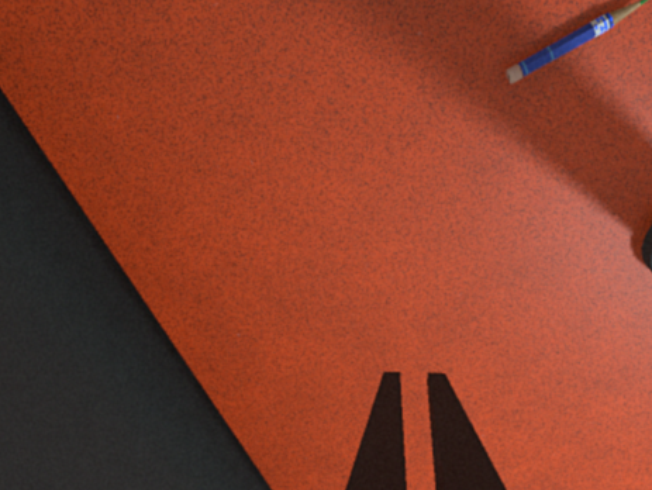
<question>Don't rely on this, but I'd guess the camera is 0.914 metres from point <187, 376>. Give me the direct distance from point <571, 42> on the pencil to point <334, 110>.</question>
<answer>about 0.173 metres</answer>
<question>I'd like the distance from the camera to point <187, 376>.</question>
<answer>about 0.685 metres</answer>
